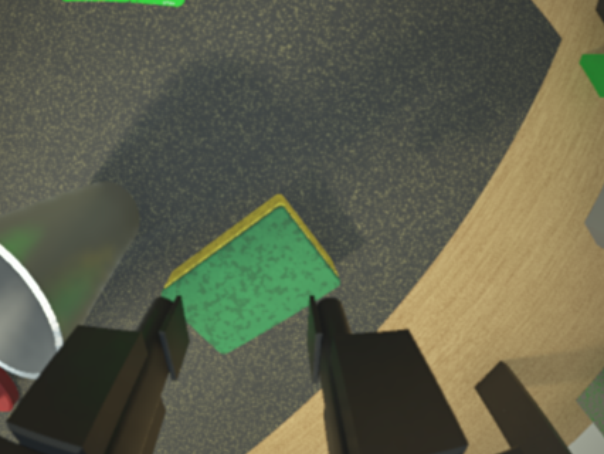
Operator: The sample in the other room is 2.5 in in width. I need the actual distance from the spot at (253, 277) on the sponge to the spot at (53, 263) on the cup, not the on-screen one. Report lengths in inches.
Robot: 4.2 in.
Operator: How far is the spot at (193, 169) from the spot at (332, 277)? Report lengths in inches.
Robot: 4 in.
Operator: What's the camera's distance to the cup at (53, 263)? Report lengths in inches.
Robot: 3.5 in.
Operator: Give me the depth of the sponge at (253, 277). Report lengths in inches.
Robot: 7 in.
